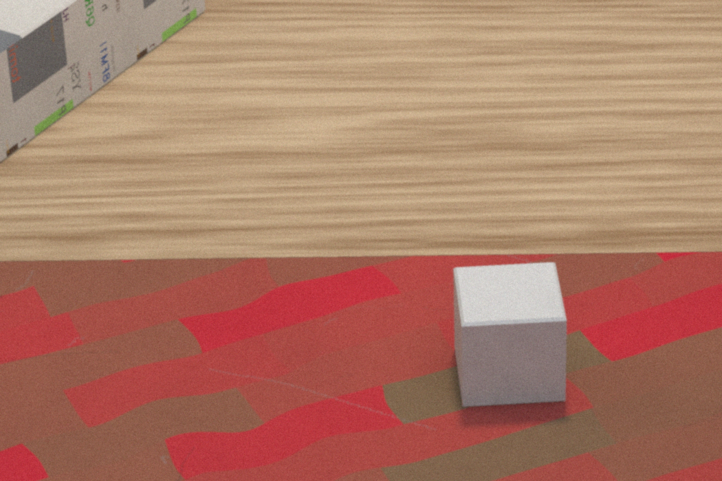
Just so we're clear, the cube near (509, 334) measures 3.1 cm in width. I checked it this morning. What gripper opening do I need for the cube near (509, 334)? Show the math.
Actual span ≈ 3.1 cm (as stated)
So the width is 3.1 cm.
